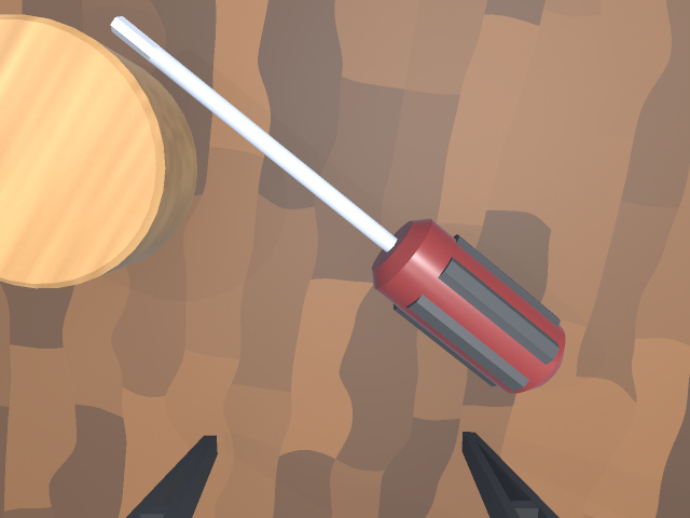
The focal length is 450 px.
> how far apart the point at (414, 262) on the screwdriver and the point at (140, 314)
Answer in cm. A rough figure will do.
7 centimetres
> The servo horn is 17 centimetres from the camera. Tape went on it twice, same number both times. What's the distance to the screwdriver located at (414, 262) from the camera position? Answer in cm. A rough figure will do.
9 centimetres
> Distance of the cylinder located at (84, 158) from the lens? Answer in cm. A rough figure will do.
9 centimetres
